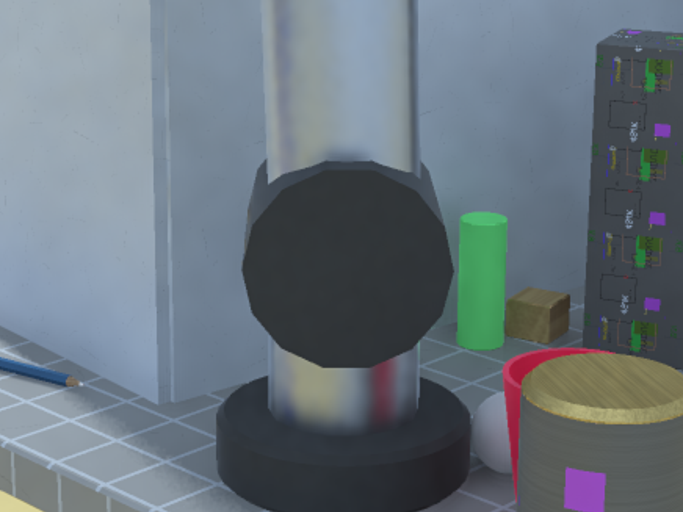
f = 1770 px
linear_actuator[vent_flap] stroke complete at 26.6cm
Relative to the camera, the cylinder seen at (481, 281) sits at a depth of 108.7cm.
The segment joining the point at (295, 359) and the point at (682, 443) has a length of 22.2cm.
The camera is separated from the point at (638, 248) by 106.1cm.
